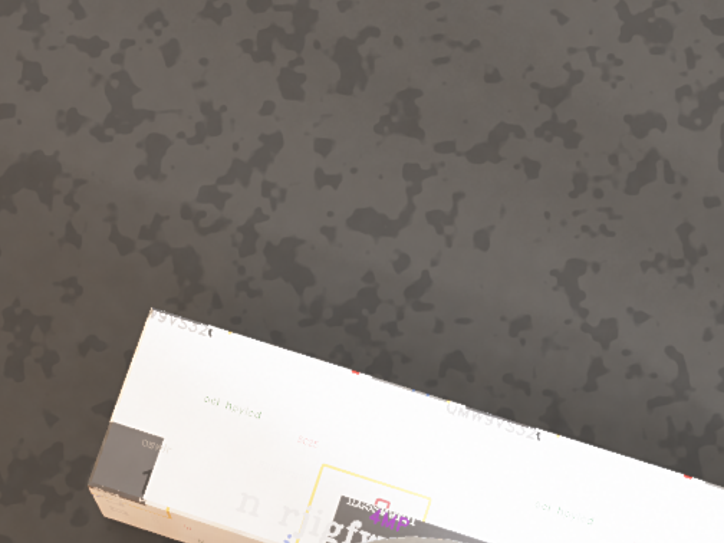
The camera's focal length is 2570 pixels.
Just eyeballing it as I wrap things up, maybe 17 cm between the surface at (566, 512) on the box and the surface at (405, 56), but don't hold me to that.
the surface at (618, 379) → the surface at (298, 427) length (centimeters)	9
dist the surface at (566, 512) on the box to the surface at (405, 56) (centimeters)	13
